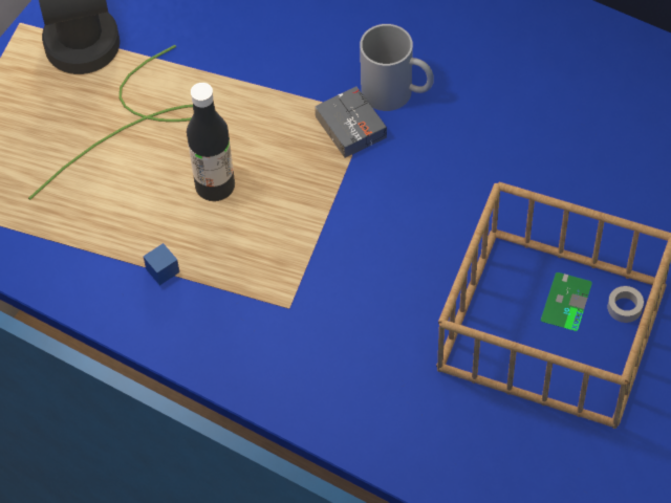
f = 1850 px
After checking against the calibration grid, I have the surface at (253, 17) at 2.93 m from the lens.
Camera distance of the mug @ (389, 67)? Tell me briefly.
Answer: Depth: 2.73 m.
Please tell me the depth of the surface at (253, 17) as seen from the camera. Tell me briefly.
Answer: It's 2.93 m away.
